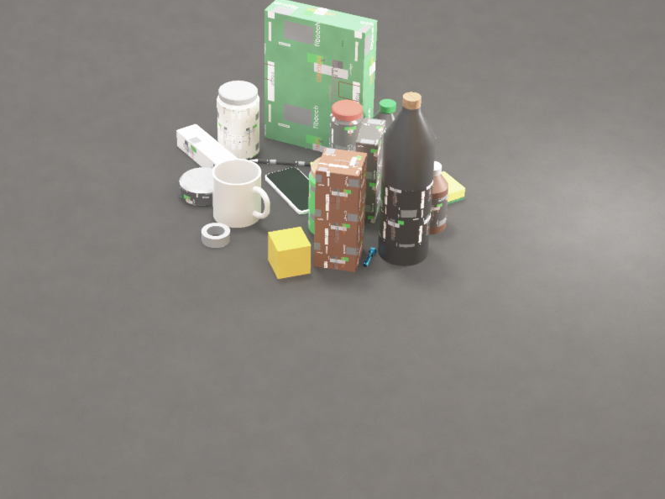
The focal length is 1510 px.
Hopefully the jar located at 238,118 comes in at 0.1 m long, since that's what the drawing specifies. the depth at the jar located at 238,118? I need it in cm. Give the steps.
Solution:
Physical span ≈ 14.6 cm
Edges: (238, 81), (238, 158)
Span in the image = 158 - 81 = 77 px
Distance from the camera = focal length × physical span / span in the image = 1510 × 14.6 / 77 = 286.3 cm
